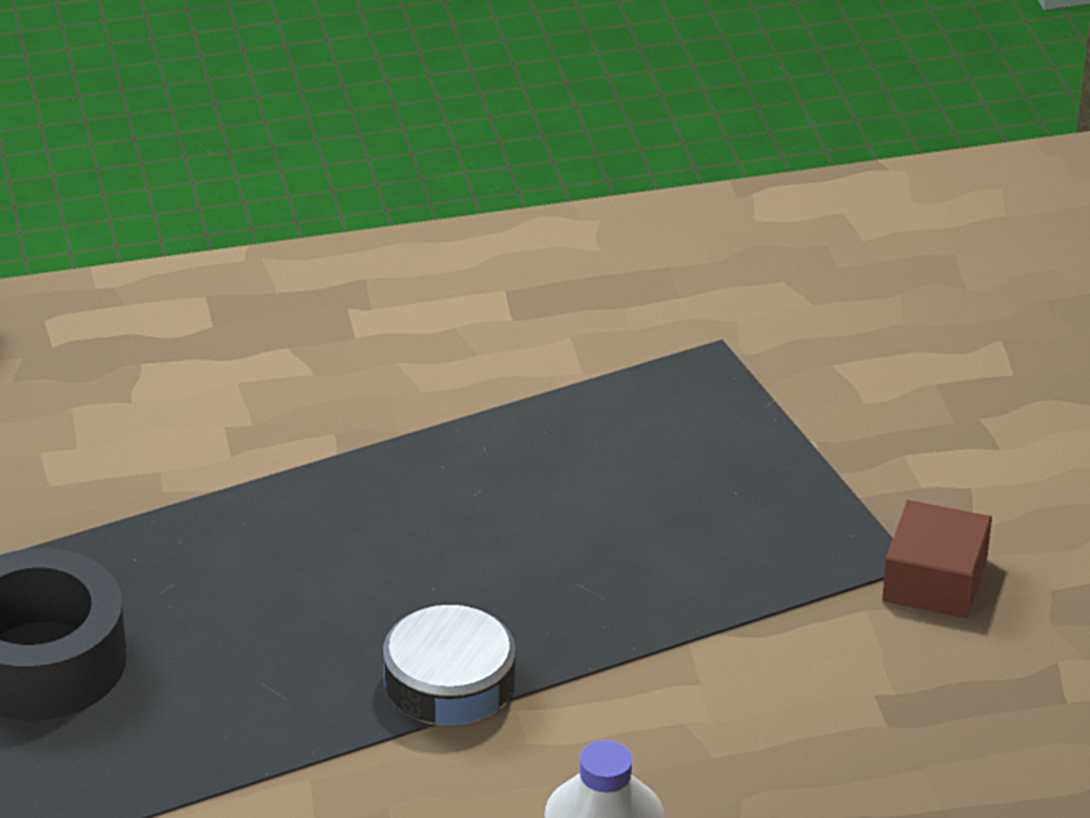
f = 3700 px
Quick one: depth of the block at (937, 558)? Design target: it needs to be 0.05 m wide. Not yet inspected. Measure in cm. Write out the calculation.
True span ≈ 6.2 cm
Edge pixels: (890, 549), (983, 568)
Apparent span = √((983 - 890)² + (568 - 549)²) = 95 px
Depth = focal length · true span / apparent span = 3700 · 6.2 / 95 = 241.5 cm
